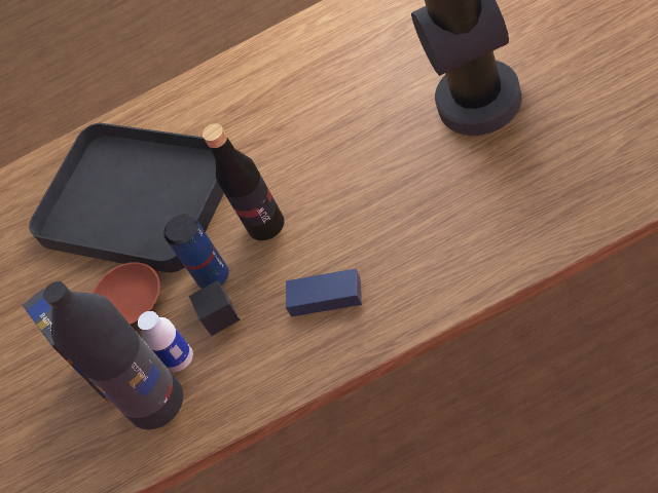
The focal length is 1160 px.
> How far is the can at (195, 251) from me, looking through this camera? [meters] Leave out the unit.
1.66
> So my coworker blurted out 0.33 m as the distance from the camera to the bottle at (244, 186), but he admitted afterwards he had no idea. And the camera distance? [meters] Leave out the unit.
1.66
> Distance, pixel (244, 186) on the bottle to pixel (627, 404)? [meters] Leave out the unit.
0.93
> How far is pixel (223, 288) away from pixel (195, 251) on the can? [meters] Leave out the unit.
0.1
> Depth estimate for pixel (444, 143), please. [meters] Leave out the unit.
1.78
